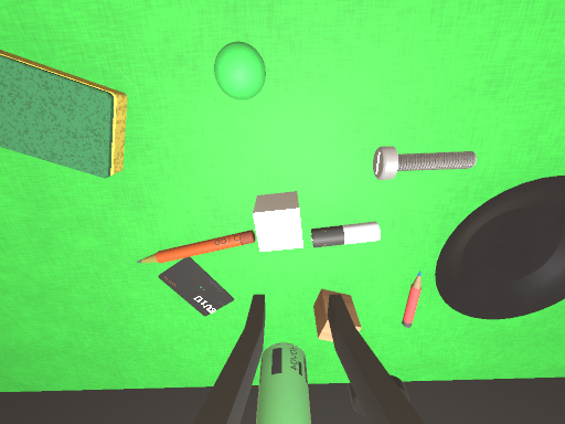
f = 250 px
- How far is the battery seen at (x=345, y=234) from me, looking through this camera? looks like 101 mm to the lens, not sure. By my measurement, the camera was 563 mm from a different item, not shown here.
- 258 mm.
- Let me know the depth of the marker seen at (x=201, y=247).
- 273 mm.
